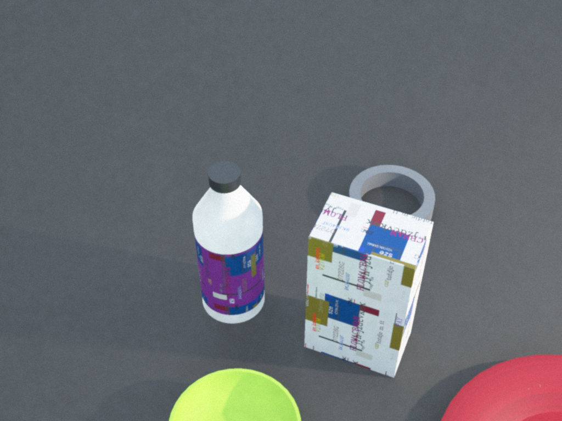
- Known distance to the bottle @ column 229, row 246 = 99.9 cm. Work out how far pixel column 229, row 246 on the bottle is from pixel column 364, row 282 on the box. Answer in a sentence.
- I get 17.9 cm.
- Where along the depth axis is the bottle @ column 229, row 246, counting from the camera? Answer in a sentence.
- That's 99.9 cm.
